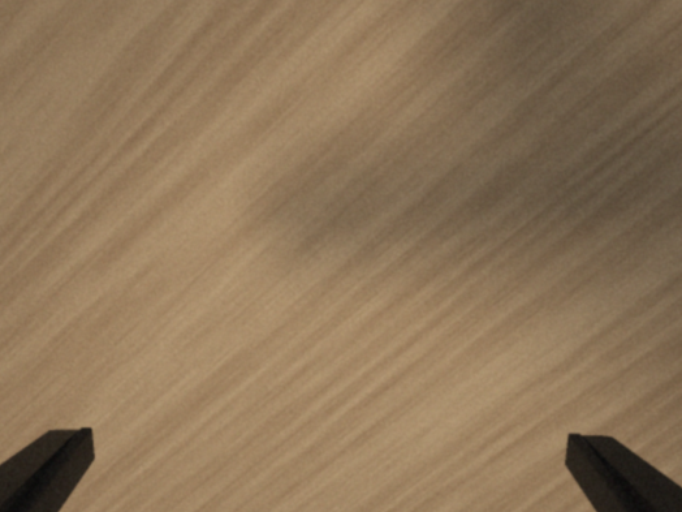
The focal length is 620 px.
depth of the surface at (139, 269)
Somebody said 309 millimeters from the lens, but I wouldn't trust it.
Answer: The depth of the surface at (139, 269) is 230 millimeters.
